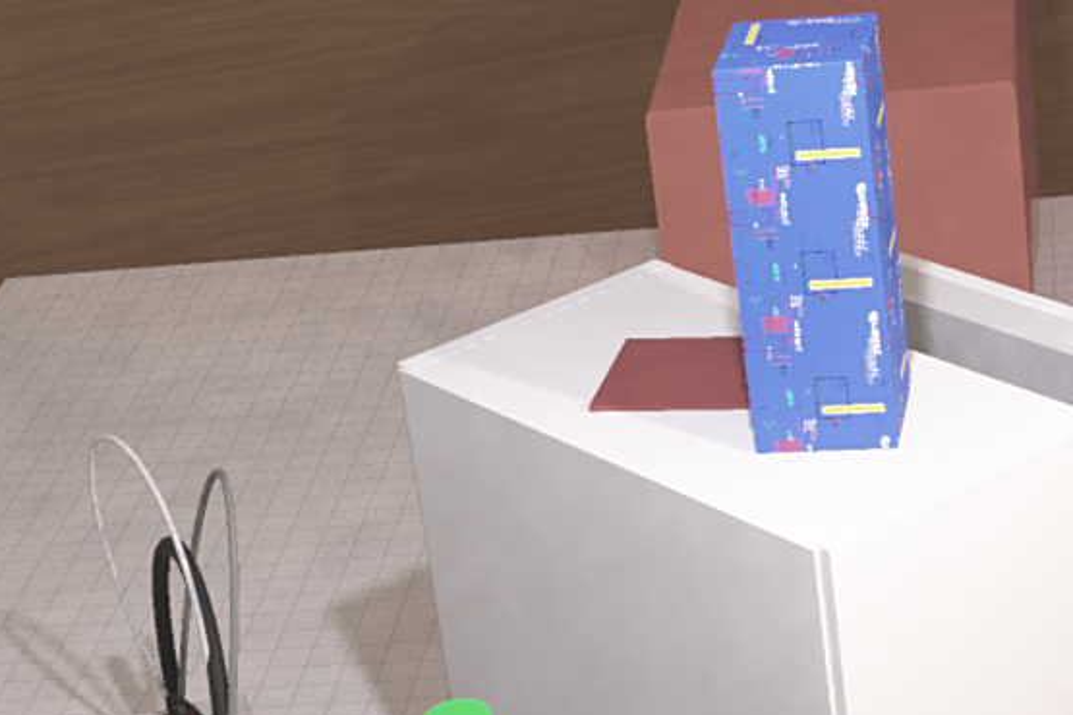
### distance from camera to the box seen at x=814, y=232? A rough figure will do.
About 5 ft.

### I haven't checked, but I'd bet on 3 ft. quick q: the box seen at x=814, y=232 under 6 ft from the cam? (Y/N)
Y.

